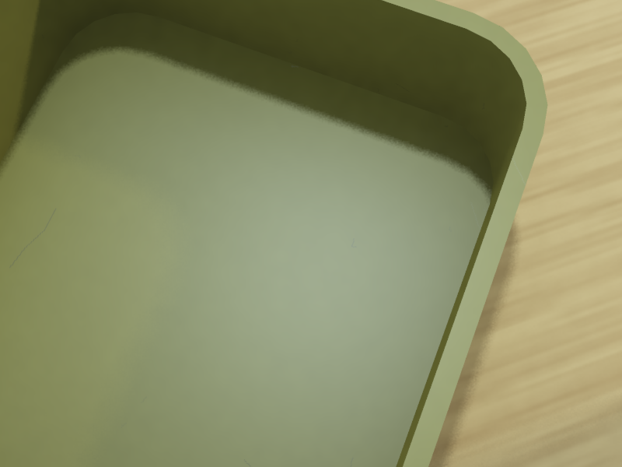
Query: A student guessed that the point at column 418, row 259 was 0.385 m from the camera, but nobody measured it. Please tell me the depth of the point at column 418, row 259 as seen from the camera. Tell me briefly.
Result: I'd say 0.296 m.
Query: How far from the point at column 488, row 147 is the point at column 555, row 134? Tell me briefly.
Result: Somewhere around 0.026 m.
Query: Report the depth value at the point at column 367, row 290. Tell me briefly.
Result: 0.293 m or so.
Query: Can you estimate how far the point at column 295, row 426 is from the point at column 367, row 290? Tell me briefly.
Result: Estimated: 0.044 m.
